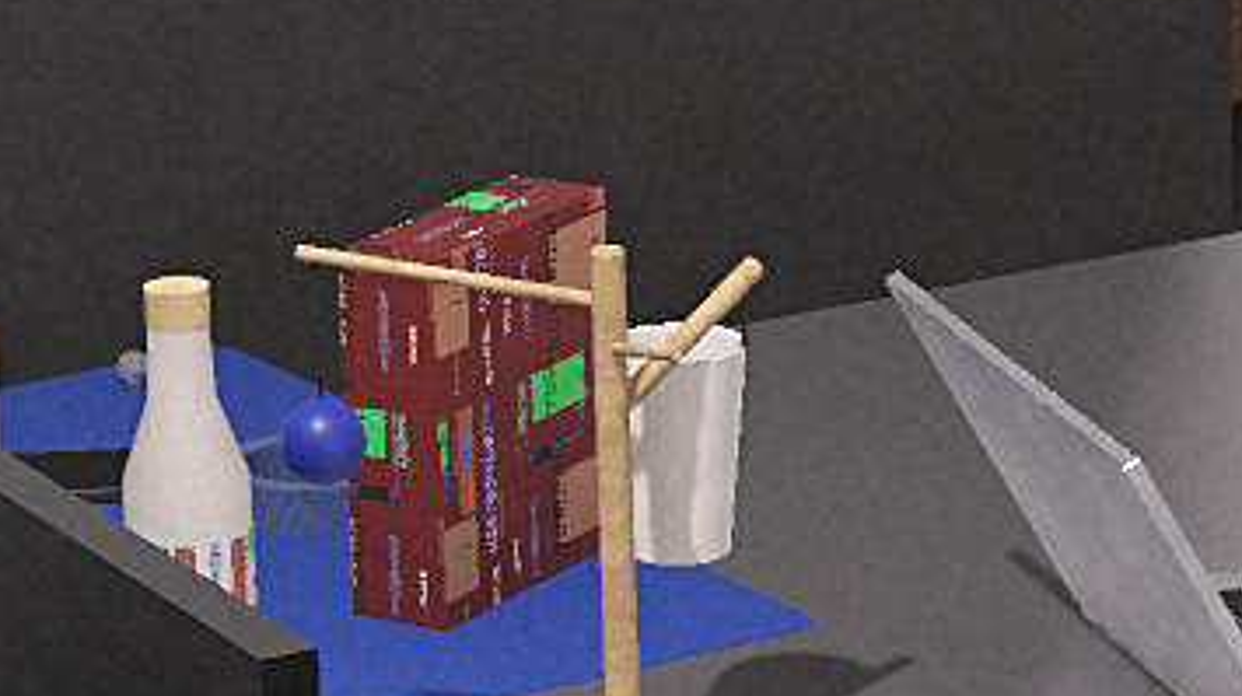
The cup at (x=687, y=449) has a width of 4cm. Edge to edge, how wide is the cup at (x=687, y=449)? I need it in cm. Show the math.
Physical span ≈ 4.0 cm (given)
No estimate is needed, so the answer is 4.0 cm.
